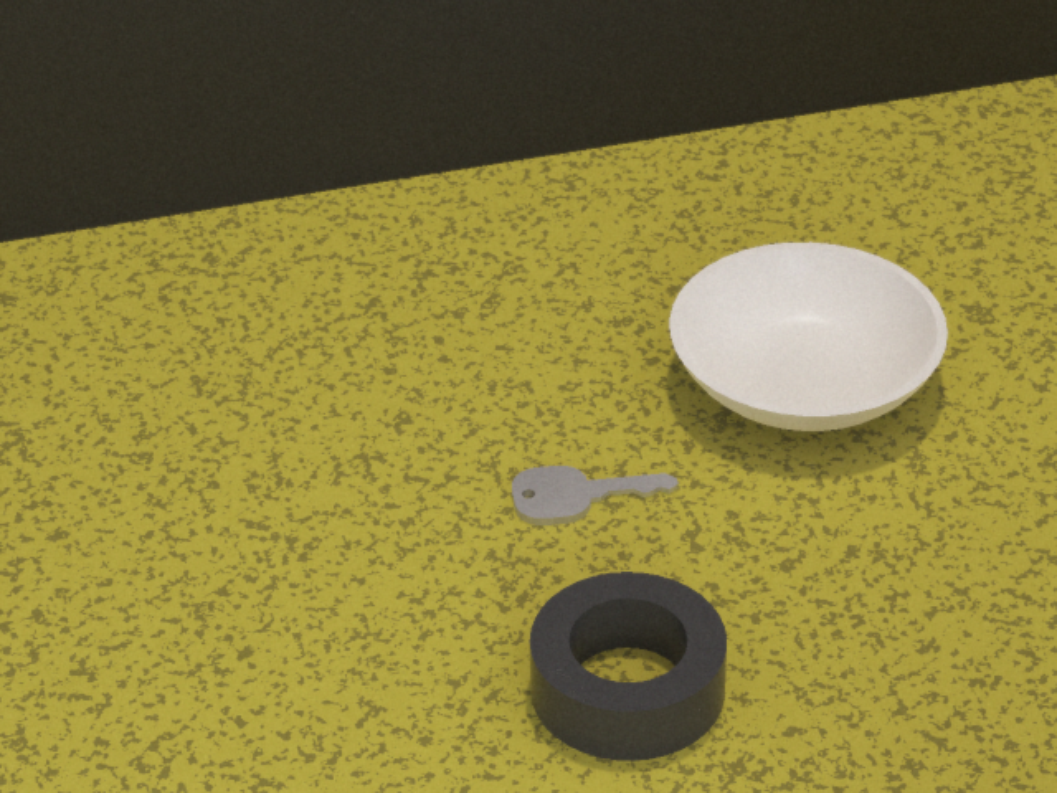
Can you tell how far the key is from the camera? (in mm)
883
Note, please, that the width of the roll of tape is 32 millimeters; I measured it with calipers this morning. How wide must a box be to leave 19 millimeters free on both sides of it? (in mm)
70
